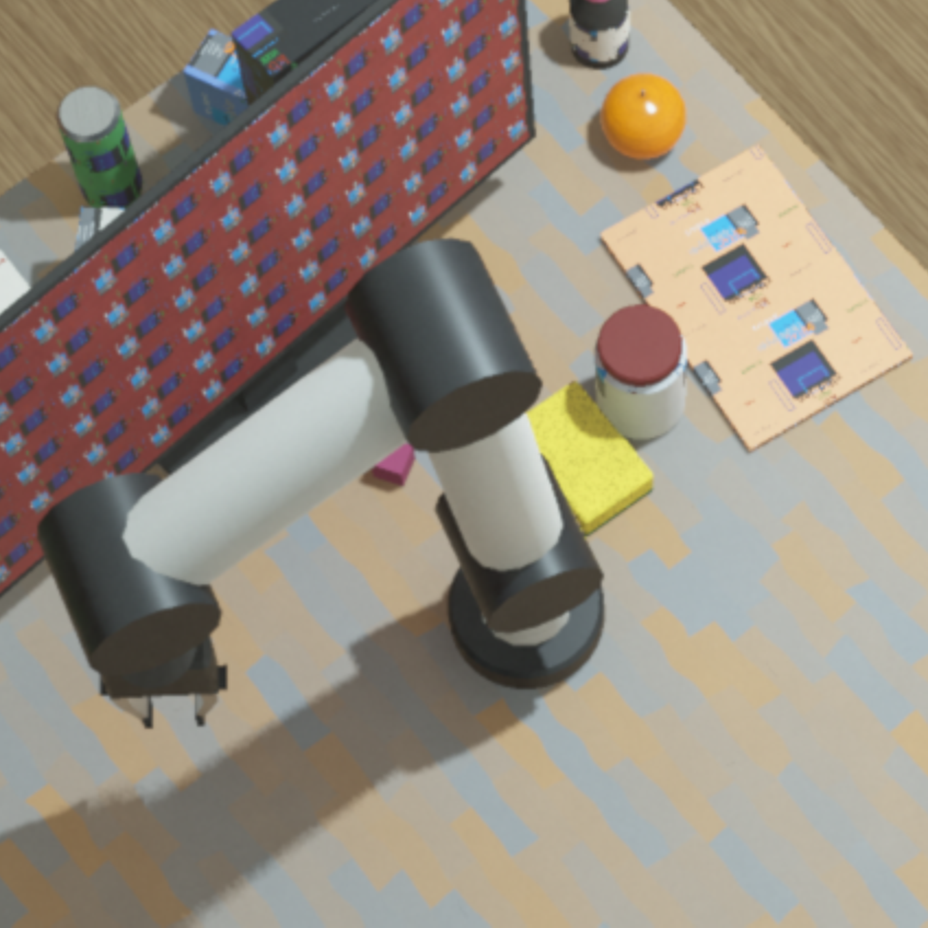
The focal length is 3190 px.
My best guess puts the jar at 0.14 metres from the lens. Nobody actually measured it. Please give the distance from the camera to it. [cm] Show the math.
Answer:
Actual span ≈ 7.0 cm
Endpoints: (596, 372), (683, 372)
Apparent span = 683 - 596 = 87 px
Distance from the camera = focal length × actual span / apparent span = 3190 × 7.0 / 87 = 256.7 cm
